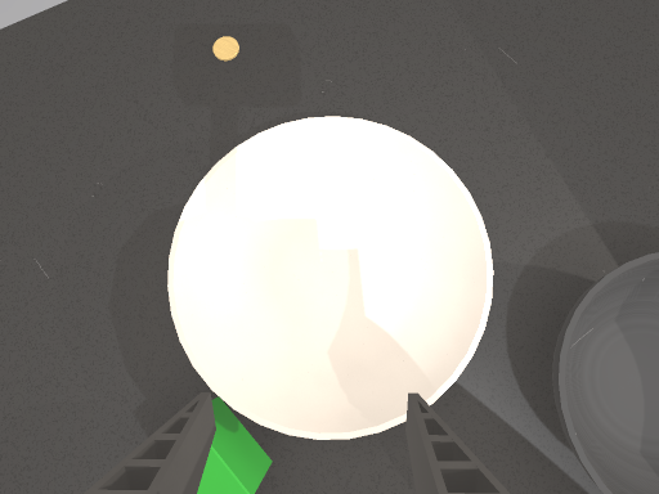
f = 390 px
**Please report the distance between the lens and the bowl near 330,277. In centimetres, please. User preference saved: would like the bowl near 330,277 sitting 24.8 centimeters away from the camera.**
approx. 23.5 centimeters

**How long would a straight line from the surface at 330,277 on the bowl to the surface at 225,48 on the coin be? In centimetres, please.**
approx. 17.8 centimeters

